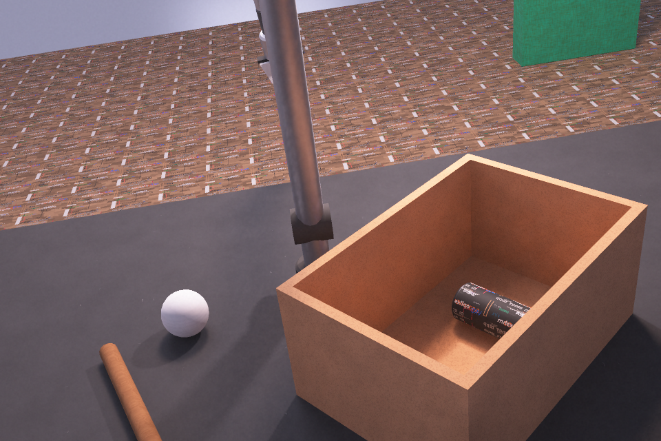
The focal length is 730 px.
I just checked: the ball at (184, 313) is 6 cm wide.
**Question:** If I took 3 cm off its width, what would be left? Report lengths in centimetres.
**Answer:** 3

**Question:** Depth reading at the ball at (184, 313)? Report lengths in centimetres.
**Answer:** 93.6

